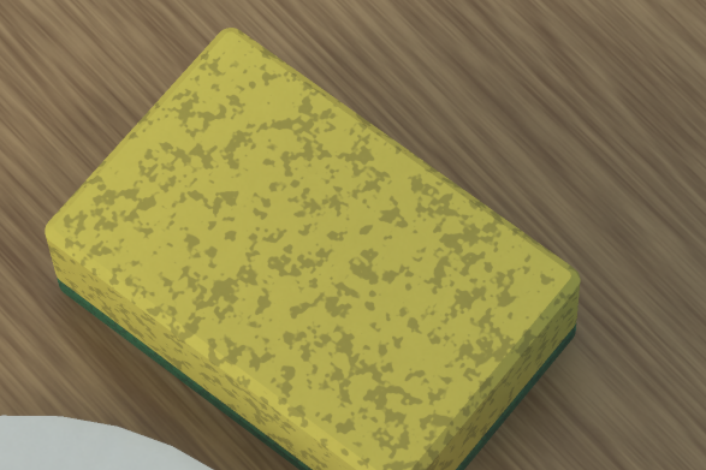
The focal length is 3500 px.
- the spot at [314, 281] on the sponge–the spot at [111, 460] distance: 6 centimeters
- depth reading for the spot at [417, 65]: 79 centimeters
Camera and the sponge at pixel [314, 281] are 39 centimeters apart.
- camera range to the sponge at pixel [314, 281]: 39 centimeters
